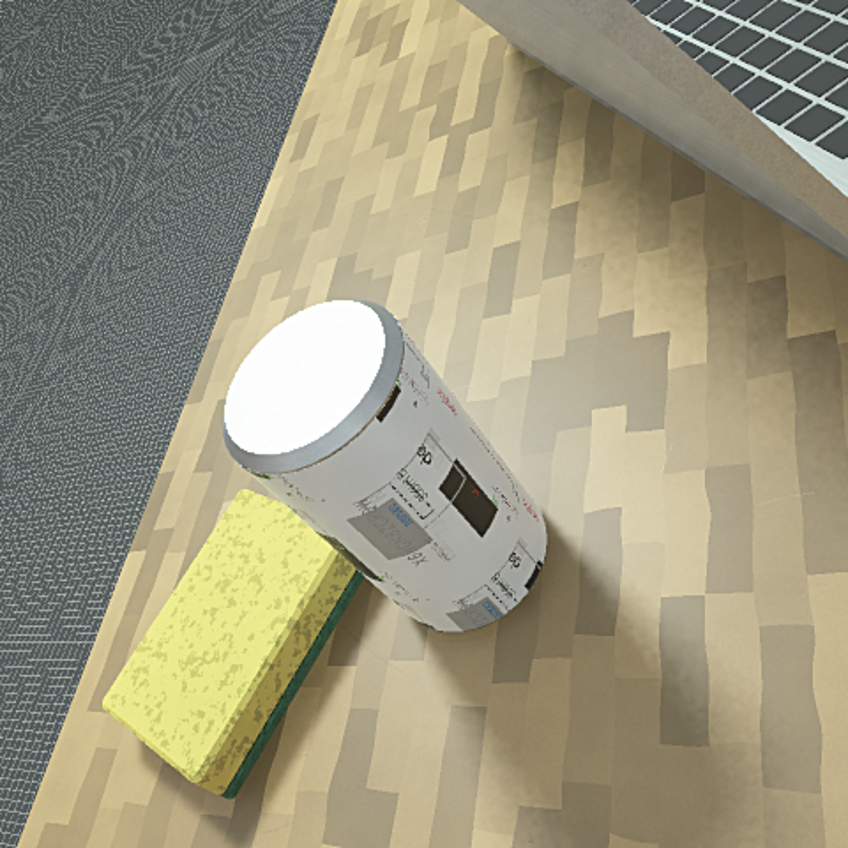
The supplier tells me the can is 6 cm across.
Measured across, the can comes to 6 cm.
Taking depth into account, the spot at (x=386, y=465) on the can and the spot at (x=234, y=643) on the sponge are 13 cm apart.
